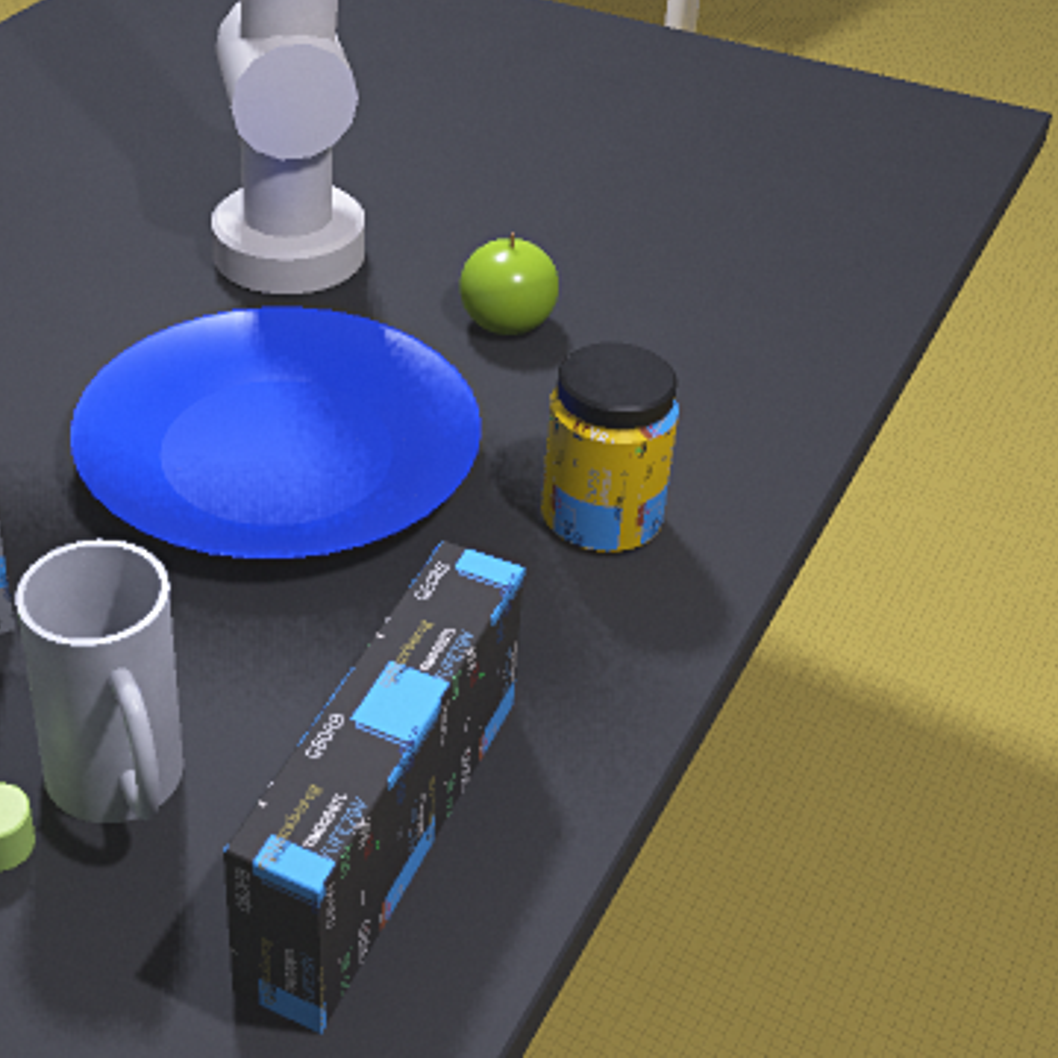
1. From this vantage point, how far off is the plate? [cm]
97.6 cm
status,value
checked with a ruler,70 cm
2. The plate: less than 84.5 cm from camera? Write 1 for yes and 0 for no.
1
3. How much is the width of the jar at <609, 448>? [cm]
4.7 cm
